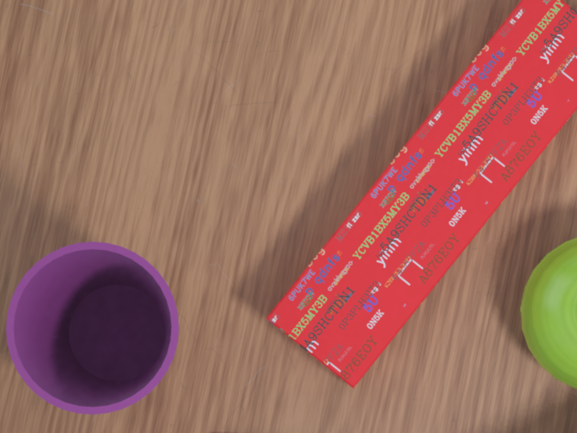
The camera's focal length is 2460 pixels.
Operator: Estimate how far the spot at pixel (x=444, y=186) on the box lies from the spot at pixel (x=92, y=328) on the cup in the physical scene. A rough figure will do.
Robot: 17 centimetres
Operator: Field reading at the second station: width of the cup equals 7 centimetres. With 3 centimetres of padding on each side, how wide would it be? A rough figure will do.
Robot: 13 centimetres
